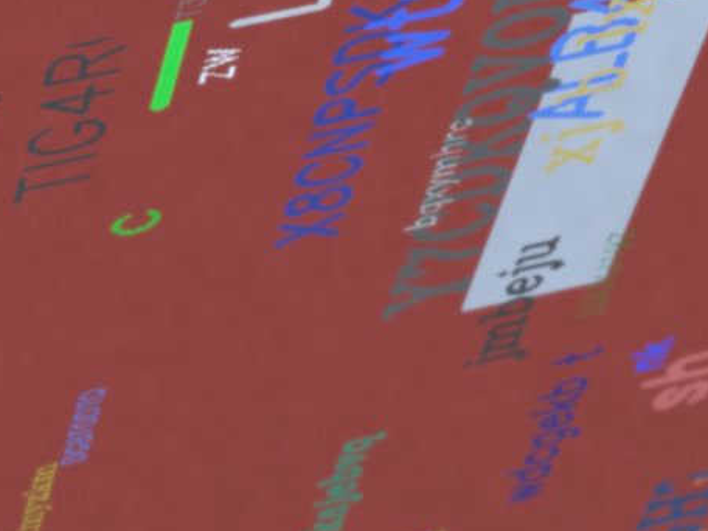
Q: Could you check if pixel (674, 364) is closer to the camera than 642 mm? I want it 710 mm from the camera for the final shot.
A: yes
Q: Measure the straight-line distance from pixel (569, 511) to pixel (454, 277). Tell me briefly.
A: Going straight from pixel (569, 511) to pixel (454, 277) covers 53 mm.
